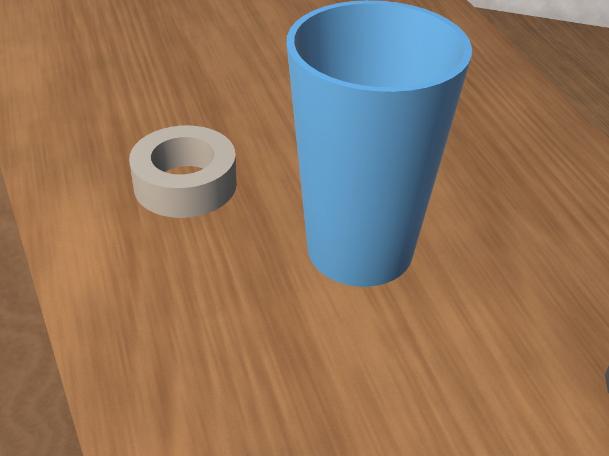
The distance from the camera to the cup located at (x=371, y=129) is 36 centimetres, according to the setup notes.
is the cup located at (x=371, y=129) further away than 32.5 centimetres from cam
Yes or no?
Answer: yes
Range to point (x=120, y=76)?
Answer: about 60 centimetres
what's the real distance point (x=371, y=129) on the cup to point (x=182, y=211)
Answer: about 16 centimetres
